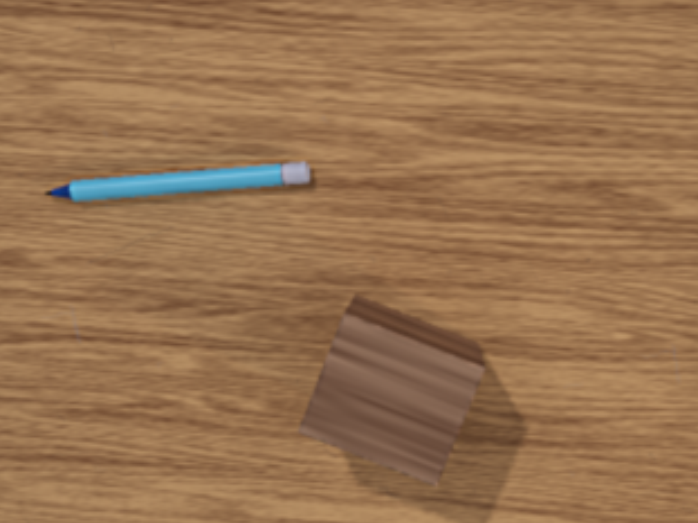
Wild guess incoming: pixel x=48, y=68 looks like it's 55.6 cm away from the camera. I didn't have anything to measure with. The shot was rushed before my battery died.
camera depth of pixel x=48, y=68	45.3 cm
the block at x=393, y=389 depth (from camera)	38.9 cm
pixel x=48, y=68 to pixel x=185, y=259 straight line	10.8 cm
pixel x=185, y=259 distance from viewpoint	45.6 cm
